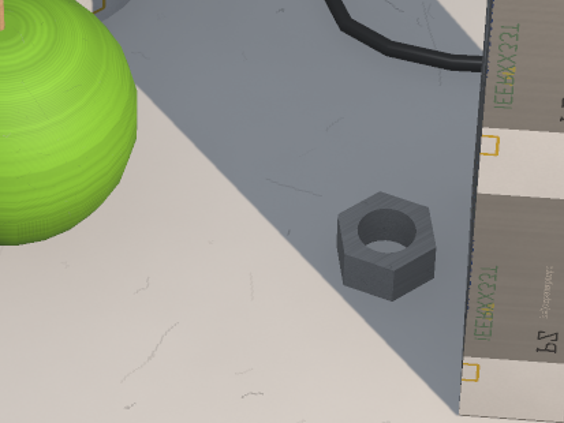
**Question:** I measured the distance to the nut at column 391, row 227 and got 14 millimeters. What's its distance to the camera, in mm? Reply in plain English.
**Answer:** I think there's been a mix-up: it looks like 1121 millimeters, not 14 millimeters.

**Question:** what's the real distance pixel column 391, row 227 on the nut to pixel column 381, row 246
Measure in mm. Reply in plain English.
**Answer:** About 7 millimeters.

